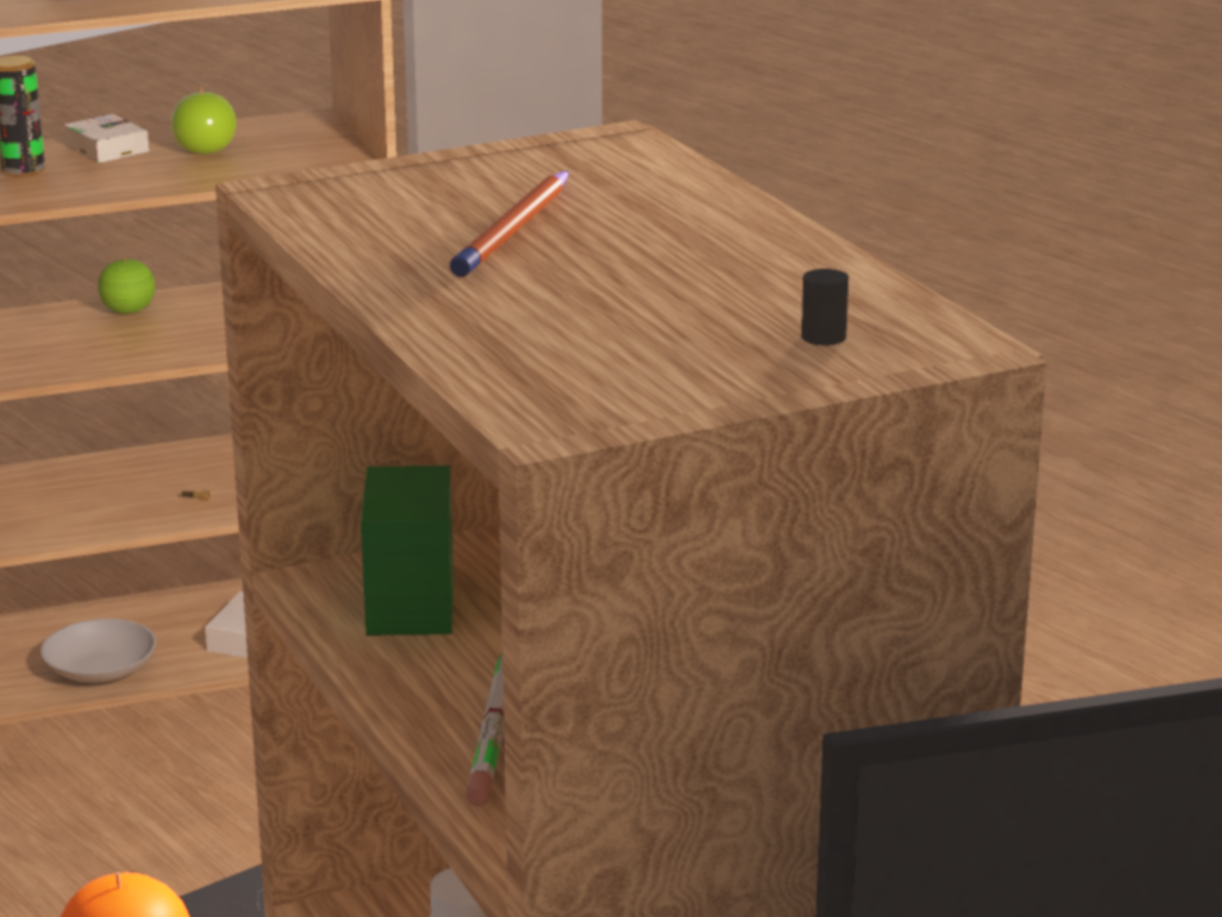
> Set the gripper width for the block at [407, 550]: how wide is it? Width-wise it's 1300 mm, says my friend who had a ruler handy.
I think there's been a mix-up: it looks like 39 mm, not 1300 mm.
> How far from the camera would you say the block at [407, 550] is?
1105 mm
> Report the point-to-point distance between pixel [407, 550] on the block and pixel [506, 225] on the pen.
156 mm
